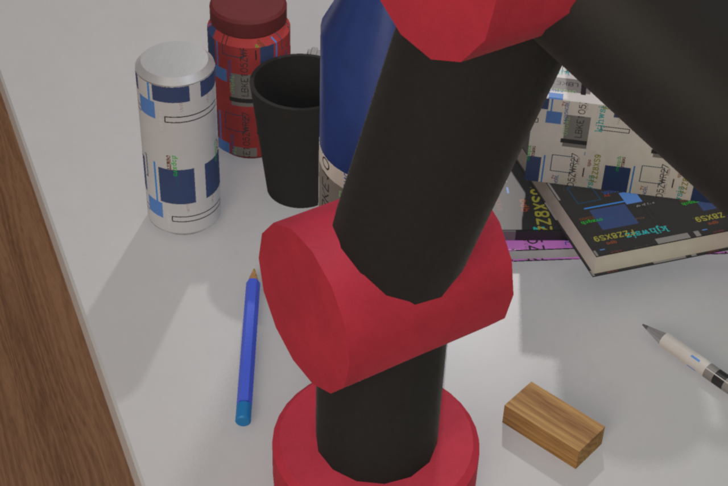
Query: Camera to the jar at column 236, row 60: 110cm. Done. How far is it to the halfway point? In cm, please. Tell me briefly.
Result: That would be 55cm.
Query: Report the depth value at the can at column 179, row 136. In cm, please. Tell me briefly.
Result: The depth is 102.5cm.
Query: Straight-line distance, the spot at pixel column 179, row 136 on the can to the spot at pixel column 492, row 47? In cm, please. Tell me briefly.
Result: 51.1cm
